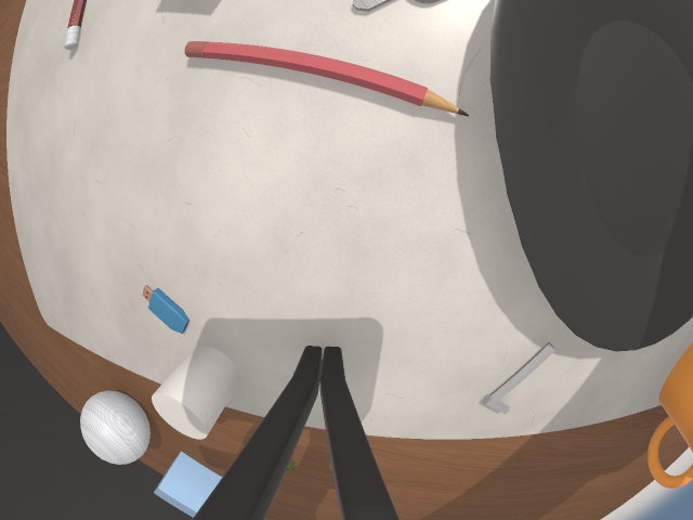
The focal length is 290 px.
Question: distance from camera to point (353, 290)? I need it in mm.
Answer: 111 mm

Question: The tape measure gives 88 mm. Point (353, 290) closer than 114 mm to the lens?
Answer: yes

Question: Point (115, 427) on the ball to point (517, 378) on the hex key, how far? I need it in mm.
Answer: 211 mm

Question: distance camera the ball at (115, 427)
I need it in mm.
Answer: 112 mm

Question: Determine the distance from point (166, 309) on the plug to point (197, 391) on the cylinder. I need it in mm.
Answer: 36 mm

